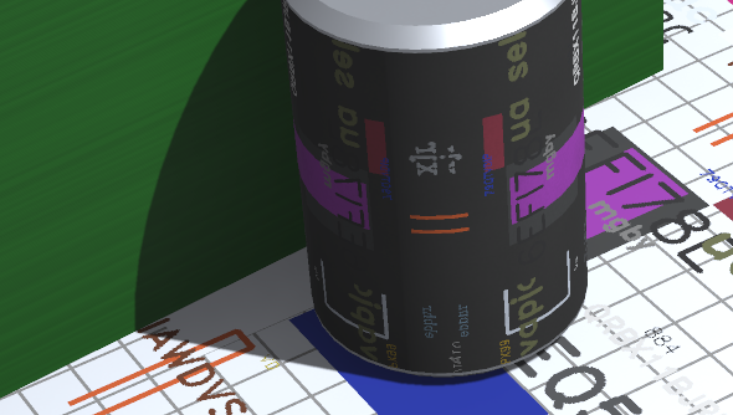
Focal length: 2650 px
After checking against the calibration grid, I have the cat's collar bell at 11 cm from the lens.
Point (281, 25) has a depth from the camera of 68.9 cm.
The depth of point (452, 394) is 68.2 cm.
